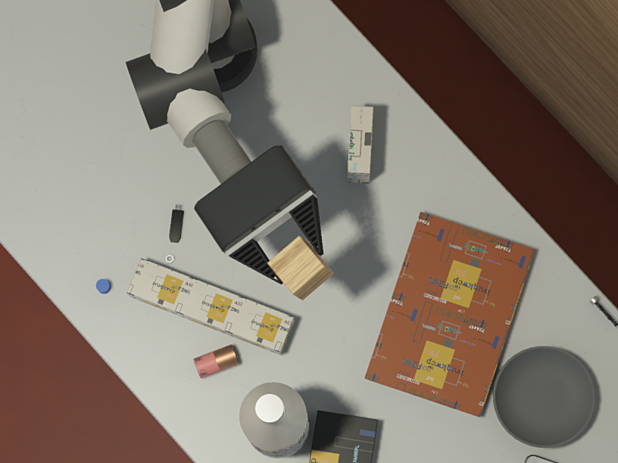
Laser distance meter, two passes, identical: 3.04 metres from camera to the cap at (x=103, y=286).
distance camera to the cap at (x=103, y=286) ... 3.04 metres
